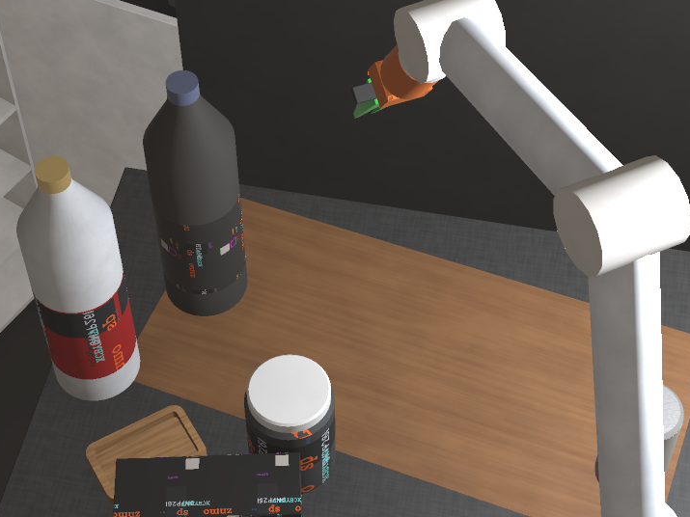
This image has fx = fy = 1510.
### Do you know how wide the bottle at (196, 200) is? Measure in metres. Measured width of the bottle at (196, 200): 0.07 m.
0.07 m

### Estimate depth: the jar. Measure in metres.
approx. 1.12 m

